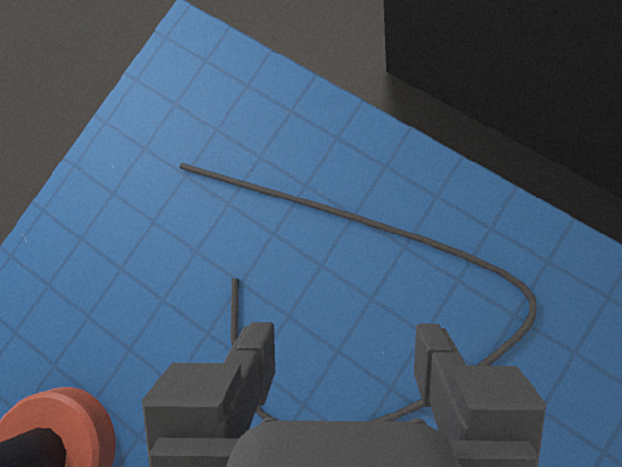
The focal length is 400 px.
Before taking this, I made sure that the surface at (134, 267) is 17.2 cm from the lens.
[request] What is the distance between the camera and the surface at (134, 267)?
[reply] 17.2 cm
